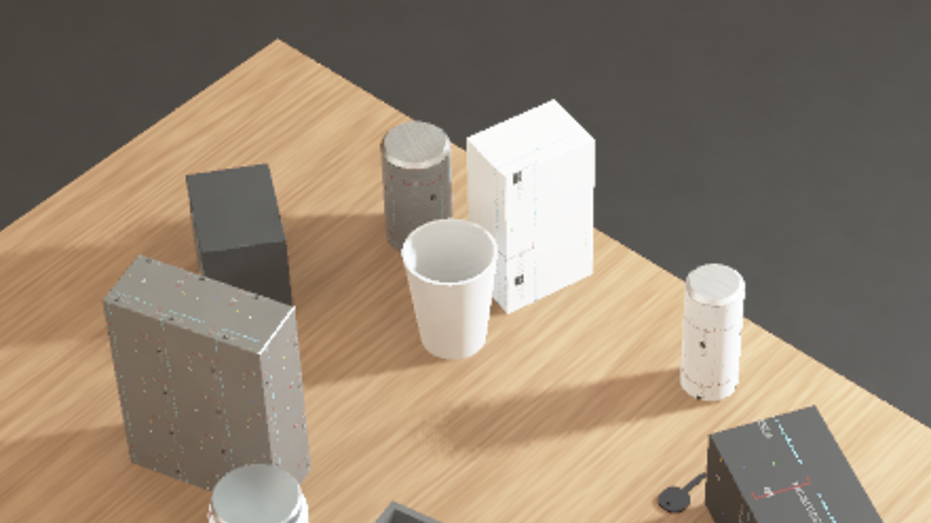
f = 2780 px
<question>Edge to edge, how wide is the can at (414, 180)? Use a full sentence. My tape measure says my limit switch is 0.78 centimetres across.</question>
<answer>The can at (414, 180) has a width of 6 centimetres.</answer>
